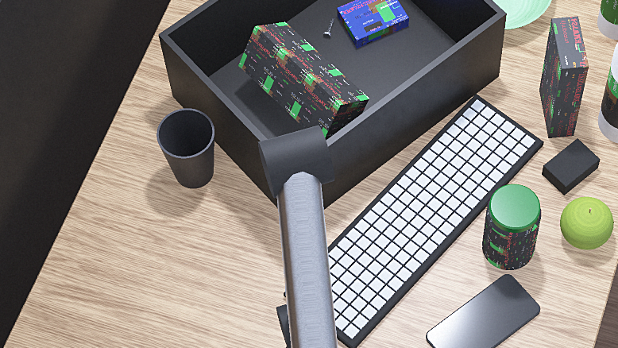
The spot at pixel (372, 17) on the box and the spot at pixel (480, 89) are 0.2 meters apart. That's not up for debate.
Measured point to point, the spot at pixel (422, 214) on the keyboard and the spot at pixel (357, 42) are 0.31 meters apart.
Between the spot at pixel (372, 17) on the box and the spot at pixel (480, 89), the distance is 0.2 meters.
